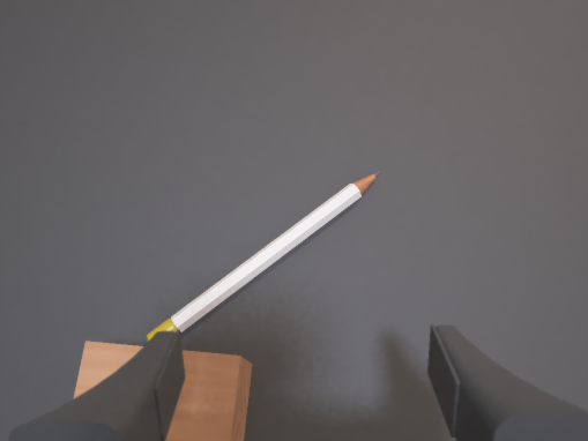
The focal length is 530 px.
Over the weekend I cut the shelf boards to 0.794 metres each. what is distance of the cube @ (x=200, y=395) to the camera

0.194 metres

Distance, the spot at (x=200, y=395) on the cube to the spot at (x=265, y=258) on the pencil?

0.084 metres

